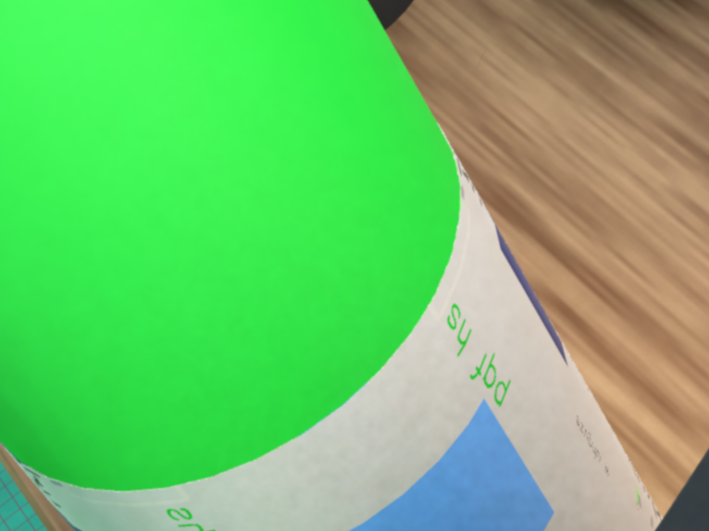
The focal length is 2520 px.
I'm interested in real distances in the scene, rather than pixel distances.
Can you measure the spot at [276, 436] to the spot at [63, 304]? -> 4 centimeters
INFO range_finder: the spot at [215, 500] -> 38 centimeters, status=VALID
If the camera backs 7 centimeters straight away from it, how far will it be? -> 45 centimeters
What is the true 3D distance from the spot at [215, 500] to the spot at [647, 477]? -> 18 centimeters
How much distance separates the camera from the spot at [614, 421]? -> 56 centimeters
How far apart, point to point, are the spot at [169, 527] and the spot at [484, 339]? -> 6 centimeters
